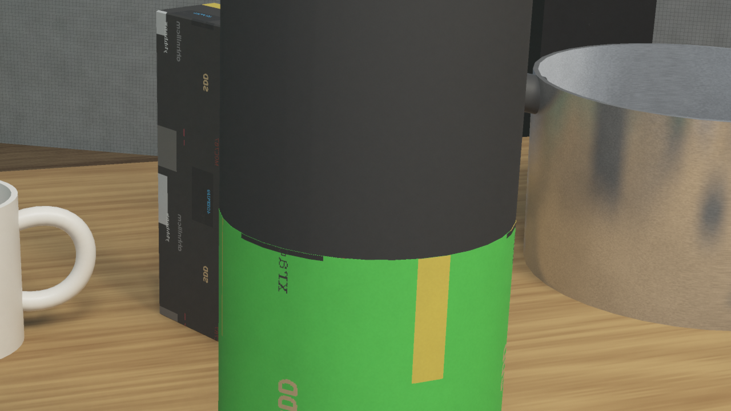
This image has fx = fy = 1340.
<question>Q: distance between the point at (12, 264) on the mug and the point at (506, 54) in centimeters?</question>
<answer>~36 cm</answer>
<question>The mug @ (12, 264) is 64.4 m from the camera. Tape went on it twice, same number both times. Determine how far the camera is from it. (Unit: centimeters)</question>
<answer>About 64.4 cm, going by the photo. Is 64.4 m a typo?</answer>
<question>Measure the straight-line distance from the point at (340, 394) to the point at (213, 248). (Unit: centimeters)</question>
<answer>Straight line: 30.1 cm.</answer>
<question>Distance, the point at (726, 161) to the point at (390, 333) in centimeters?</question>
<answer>About 36.9 cm, straight-line.</answer>
